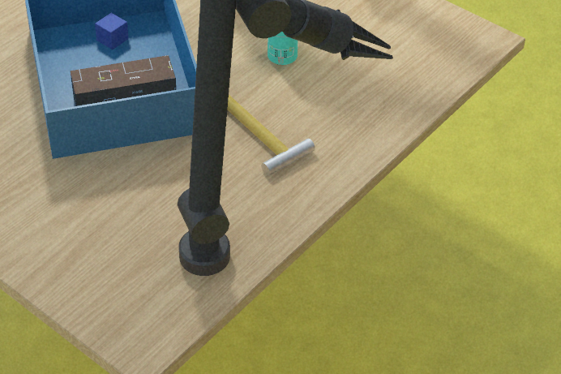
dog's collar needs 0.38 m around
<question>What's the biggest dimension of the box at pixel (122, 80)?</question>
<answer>0.2 m.</answer>
